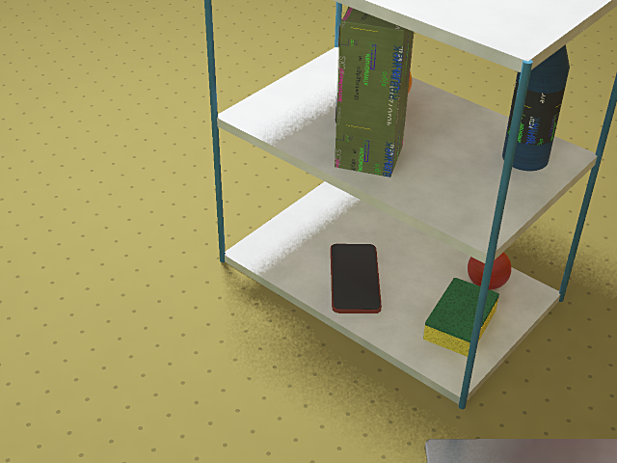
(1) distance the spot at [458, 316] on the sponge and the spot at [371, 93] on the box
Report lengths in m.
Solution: 0.363 m.
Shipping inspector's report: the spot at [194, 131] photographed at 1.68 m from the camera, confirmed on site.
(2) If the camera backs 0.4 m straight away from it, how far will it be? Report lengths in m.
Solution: 2.08 m.
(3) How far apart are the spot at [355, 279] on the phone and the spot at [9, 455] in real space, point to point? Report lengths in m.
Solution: 0.531 m.
